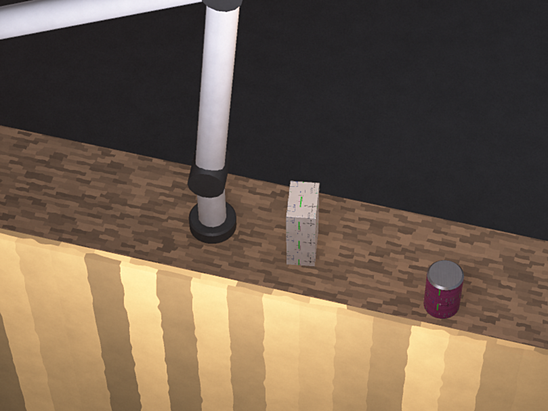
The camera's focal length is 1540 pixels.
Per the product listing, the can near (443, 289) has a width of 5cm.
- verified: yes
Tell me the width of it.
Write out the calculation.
True size: about 5.0 cm (given)
No estimate is needed, so the answer is 5.0 cm.
